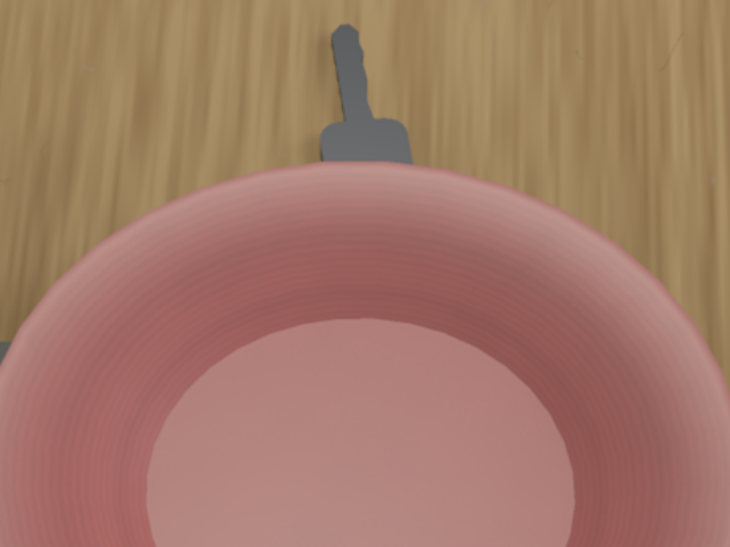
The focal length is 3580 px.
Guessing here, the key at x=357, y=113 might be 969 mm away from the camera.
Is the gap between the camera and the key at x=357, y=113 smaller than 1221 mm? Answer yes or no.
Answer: yes
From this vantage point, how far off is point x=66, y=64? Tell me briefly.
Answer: Roughly 907 mm.
